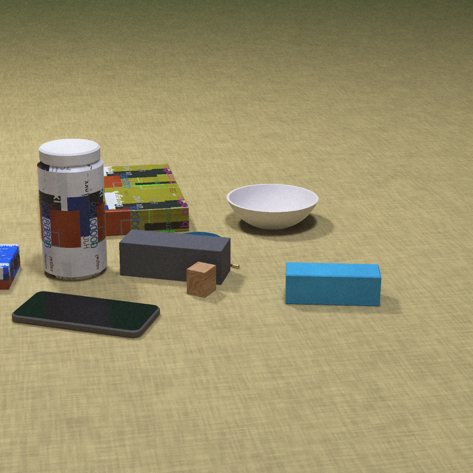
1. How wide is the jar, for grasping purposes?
7.1 cm
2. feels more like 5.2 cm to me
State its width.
7.1 cm
